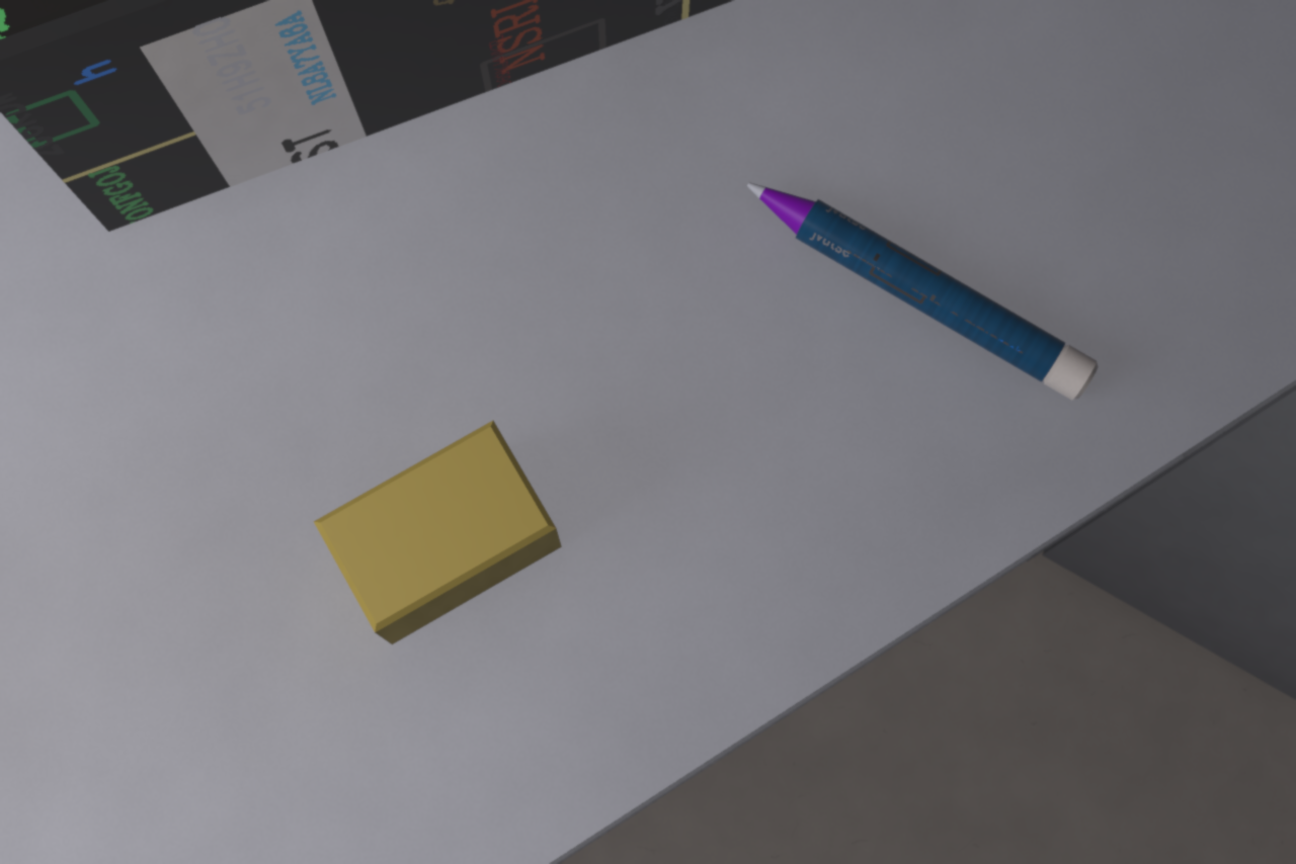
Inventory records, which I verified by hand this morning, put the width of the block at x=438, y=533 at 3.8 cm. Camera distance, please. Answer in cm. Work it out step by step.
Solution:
Physical size = 3.8 cm (from the question)
Endpoints: (349, 585), (529, 482)
Size in pixels = √((529 − 349)² + (585 − 482)²) = 207 px
Focal length ≈ 1740 px
Distance = focal length × physical size / size in pixels = 1740 × 3.8 / 207 = 31.9 cm
